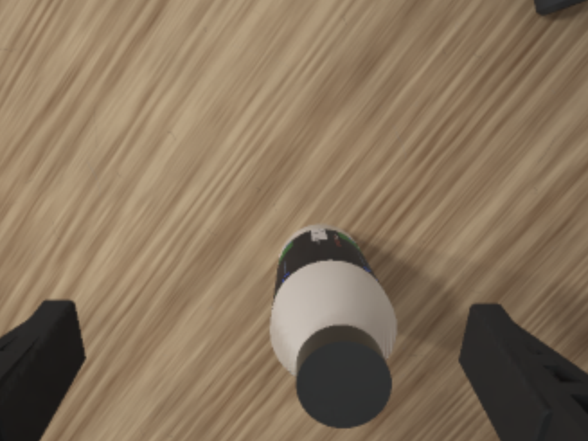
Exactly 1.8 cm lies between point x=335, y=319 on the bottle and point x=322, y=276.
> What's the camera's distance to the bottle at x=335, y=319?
12.5 cm from the camera.
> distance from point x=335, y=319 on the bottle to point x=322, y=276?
I get 1.8 cm.
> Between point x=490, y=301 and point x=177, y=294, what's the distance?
Straight line: 14.7 cm.
